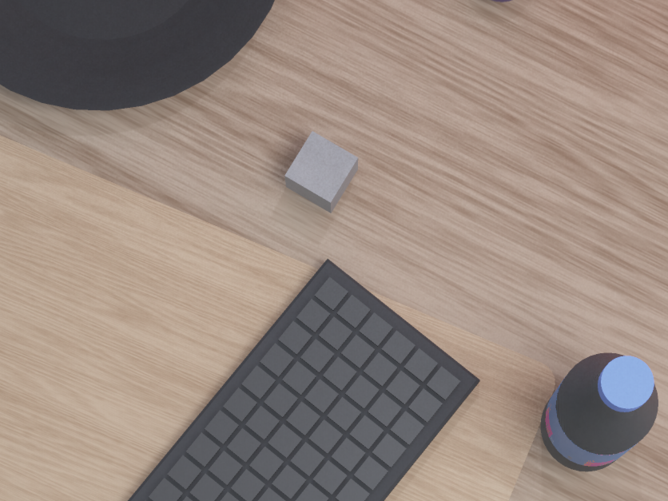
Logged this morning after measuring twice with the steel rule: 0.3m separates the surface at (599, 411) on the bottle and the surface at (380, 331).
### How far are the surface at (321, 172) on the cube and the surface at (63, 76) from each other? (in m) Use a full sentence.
The Euclidean distance from the surface at (321, 172) on the cube to the surface at (63, 76) measures 0.26m.

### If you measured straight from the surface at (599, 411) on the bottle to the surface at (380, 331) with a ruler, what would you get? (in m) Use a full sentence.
The Euclidean distance from the surface at (599, 411) on the bottle to the surface at (380, 331) measures 0.3m.

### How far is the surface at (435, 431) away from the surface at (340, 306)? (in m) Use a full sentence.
The vector from the surface at (435, 431) to the surface at (340, 306) has a length of 0.14m.

